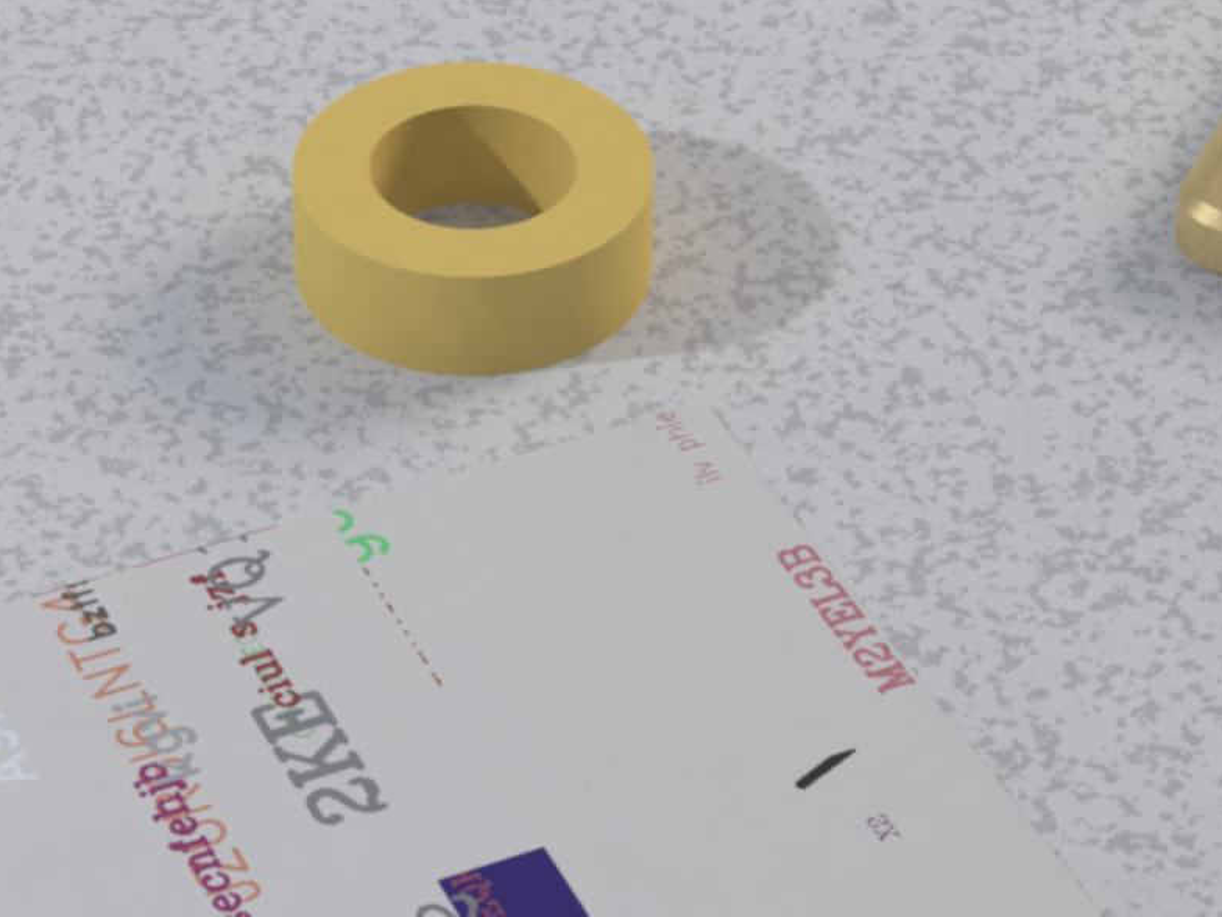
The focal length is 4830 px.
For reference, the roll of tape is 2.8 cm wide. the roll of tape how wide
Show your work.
True size = 2.8 cm, as given
There's nothing to calculate: the width is 2.8 cm.
